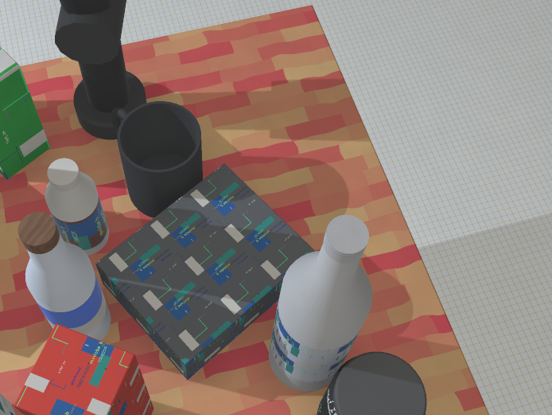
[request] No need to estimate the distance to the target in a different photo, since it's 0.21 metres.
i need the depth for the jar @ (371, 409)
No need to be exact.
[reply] 0.66 metres
